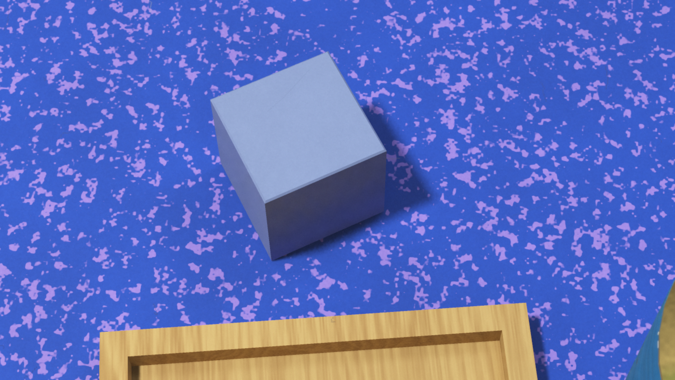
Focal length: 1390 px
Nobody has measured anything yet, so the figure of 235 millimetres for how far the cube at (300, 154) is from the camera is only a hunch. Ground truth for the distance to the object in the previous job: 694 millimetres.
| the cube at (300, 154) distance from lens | 363 millimetres |
